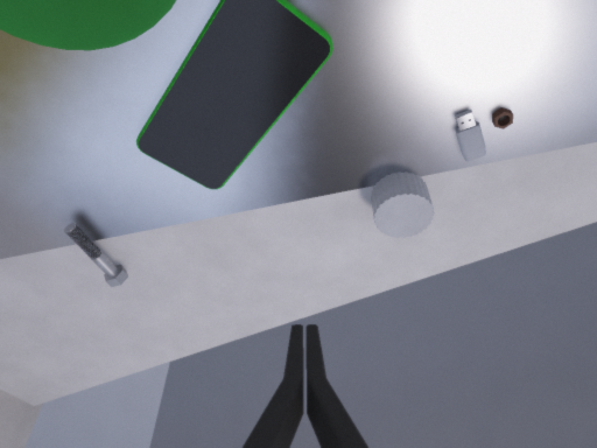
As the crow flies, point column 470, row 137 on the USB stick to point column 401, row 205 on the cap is 7 cm.
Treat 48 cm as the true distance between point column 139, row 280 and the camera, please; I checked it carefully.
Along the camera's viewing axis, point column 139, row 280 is 48 cm out.
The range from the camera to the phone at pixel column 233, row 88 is 32 cm.
